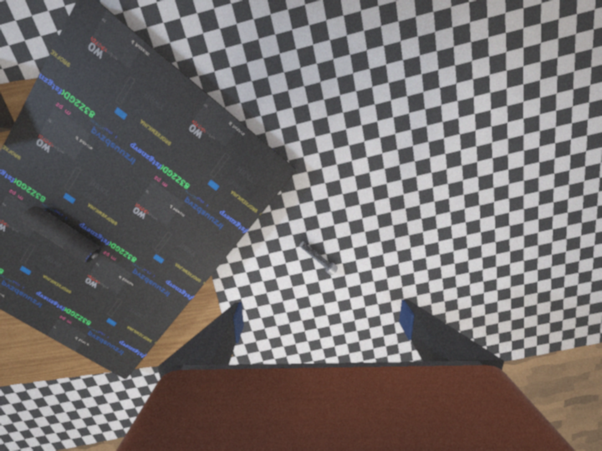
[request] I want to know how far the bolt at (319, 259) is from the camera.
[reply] 215 millimetres
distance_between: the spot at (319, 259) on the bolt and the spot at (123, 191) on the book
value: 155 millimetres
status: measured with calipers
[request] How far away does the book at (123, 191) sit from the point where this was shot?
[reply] 191 millimetres
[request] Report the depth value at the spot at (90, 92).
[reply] 173 millimetres
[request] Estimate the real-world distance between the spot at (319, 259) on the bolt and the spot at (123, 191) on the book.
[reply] 155 millimetres
